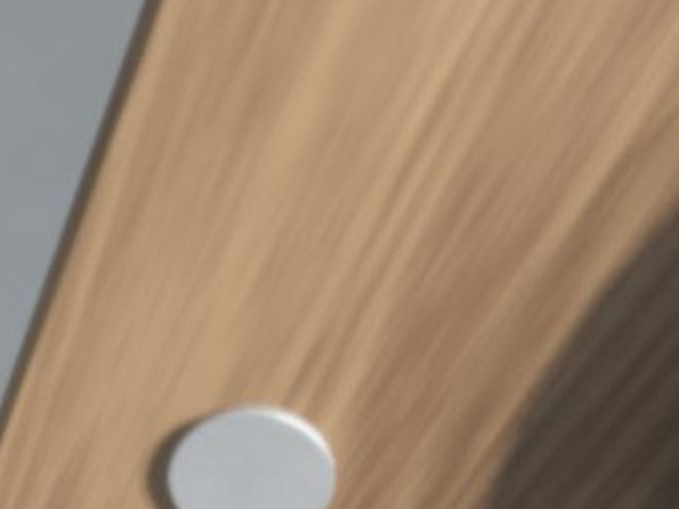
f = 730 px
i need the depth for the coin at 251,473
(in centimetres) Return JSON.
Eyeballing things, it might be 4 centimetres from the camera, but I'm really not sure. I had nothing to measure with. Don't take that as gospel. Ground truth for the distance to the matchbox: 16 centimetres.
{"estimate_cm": 9}
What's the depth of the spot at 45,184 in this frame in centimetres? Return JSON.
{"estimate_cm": 87}
